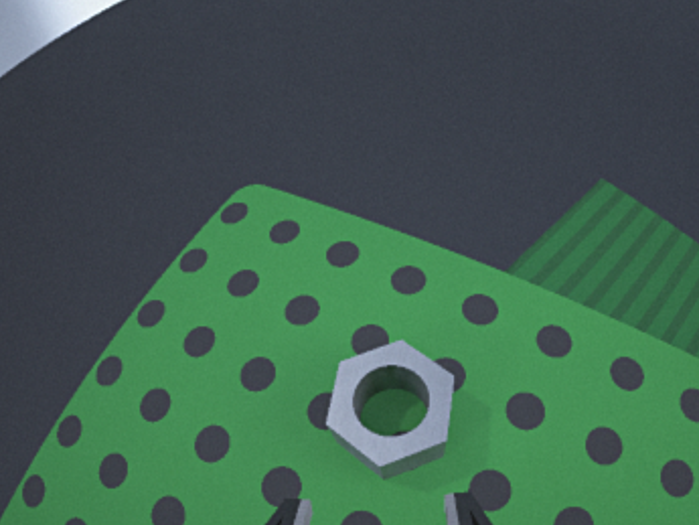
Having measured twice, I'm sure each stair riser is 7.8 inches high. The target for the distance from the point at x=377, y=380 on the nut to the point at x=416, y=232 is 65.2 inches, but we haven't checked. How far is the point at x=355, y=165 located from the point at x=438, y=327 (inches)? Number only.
56.4
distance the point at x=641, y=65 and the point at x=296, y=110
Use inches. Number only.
63.6
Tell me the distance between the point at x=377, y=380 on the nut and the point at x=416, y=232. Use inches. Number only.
48.1
